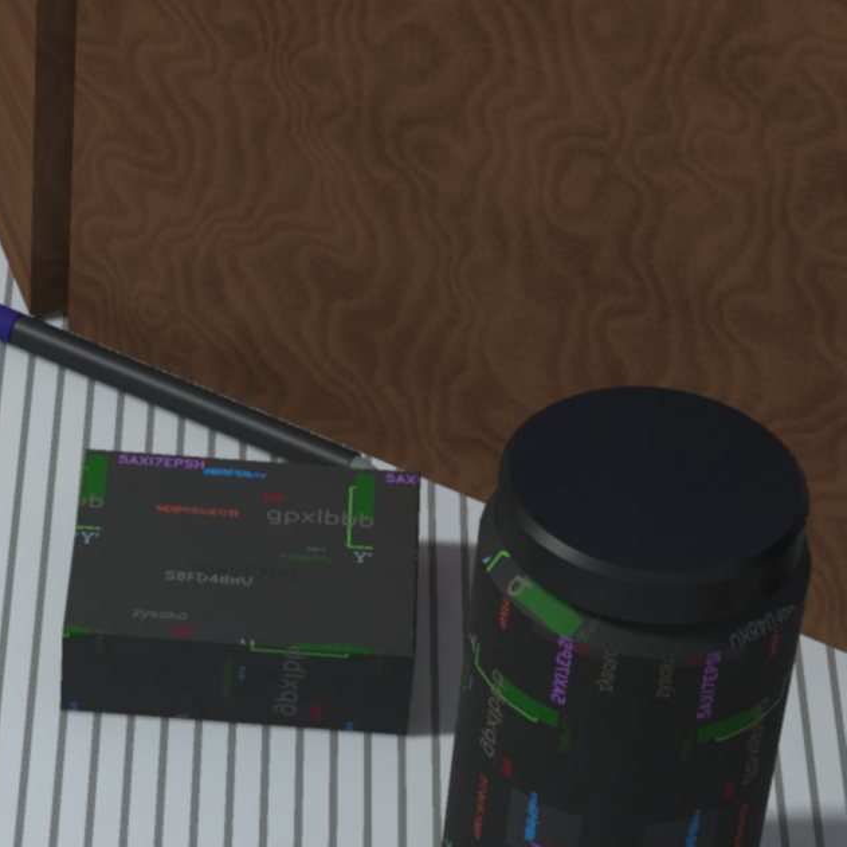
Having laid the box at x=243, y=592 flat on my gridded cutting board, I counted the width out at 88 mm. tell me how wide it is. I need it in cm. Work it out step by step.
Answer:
Actual span = 8.8 cm, as given
Answer: 8.8 cm
